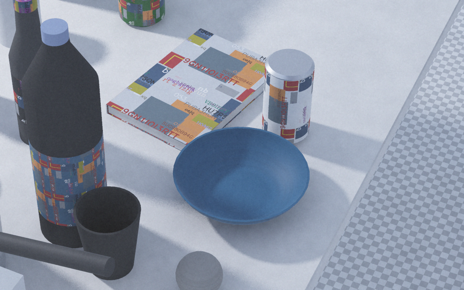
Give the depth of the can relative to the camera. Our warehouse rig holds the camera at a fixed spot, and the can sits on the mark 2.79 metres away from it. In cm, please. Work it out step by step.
Distance from the camera ≈ 279.0 cm (given)
Answer: 279.0 cm
